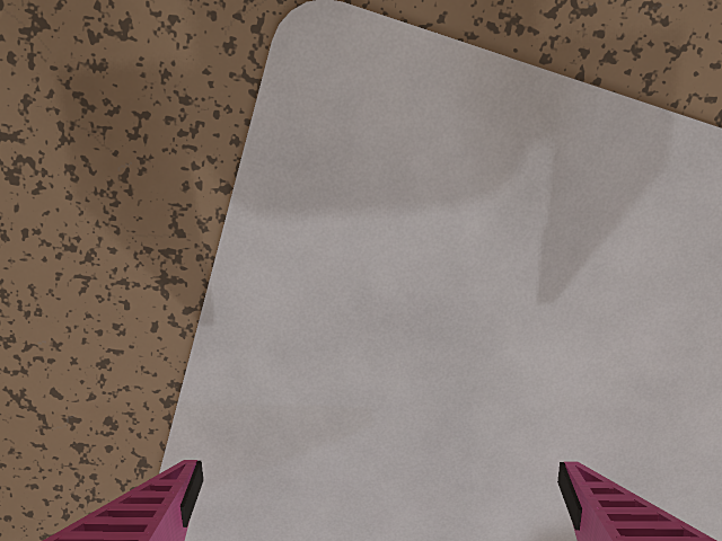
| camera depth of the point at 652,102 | 172 mm |
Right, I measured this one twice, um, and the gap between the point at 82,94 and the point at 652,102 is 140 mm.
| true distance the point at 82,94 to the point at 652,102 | 140 mm |
